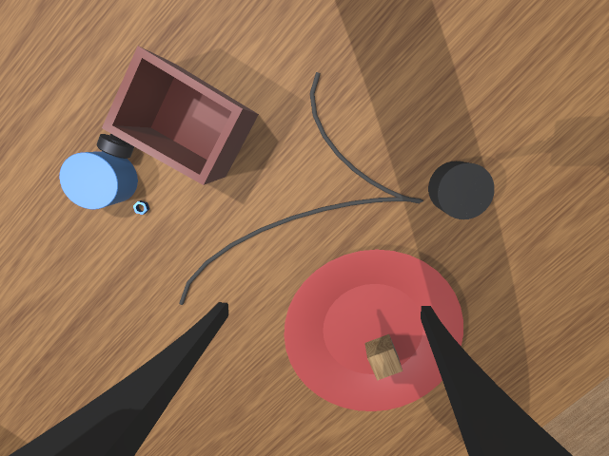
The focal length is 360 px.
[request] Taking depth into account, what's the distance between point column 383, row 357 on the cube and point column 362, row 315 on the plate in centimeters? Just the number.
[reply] 5.1
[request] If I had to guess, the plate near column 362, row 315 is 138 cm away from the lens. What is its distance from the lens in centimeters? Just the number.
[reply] 41.9
